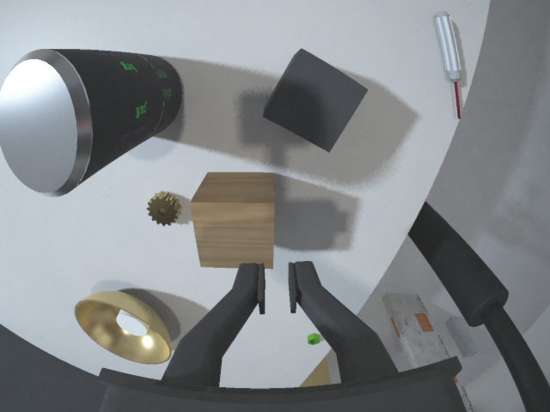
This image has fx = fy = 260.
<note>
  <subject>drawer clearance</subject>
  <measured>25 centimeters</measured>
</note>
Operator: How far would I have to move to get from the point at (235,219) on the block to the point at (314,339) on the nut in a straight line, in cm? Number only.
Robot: 23.5
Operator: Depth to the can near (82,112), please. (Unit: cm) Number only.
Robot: 7.1
